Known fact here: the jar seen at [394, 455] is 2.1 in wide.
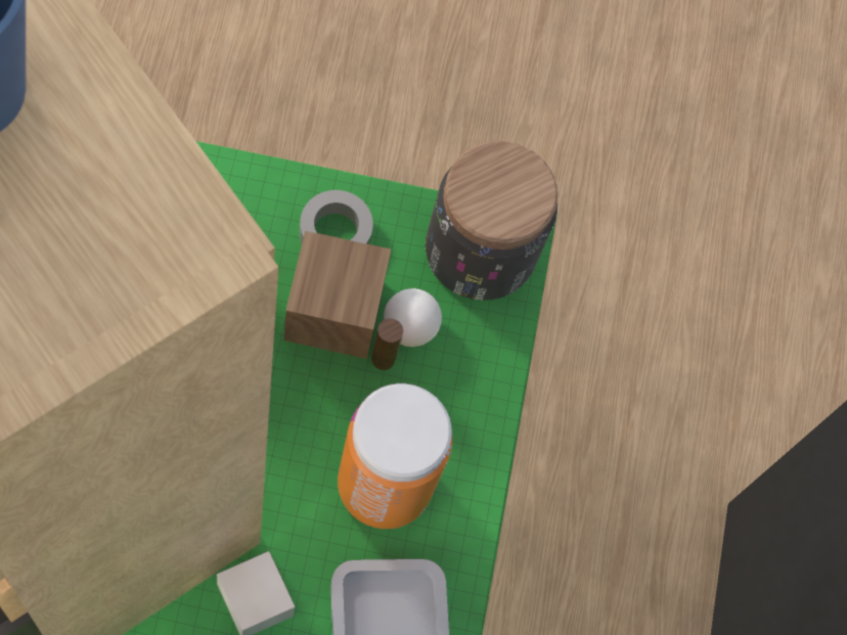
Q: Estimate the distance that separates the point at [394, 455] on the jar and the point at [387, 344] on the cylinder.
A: 4.4 in.
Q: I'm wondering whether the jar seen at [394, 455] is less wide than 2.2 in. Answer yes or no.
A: Yes.
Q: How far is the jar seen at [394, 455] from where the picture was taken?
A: 34.5 in.
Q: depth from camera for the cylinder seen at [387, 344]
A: 38.2 in.
